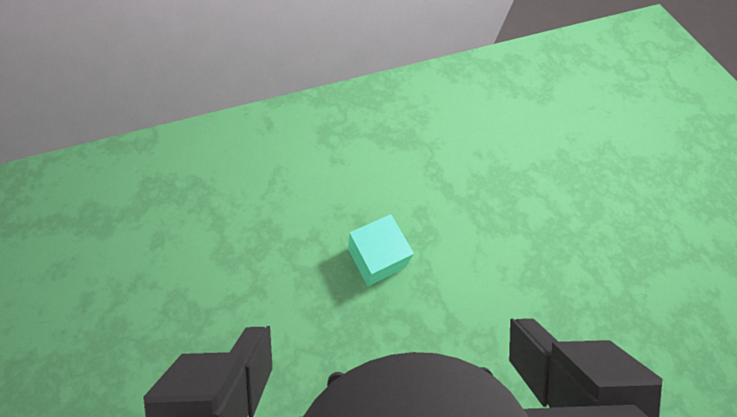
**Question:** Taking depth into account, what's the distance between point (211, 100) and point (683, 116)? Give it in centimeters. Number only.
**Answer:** 79

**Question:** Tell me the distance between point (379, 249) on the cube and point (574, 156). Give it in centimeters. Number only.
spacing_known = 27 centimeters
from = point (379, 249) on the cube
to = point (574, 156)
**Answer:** 27

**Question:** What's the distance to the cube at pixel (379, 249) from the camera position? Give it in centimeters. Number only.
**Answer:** 33.6

